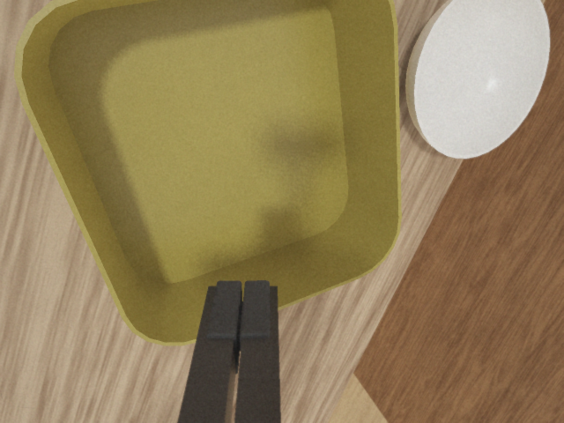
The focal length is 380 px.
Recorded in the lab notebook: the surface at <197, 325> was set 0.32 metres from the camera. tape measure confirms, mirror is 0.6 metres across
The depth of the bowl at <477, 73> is 0.411 metres.
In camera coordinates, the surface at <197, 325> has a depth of 0.32 metres.
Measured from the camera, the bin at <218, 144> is 0.341 metres away.
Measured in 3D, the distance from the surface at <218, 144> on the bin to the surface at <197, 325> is 0.157 metres.
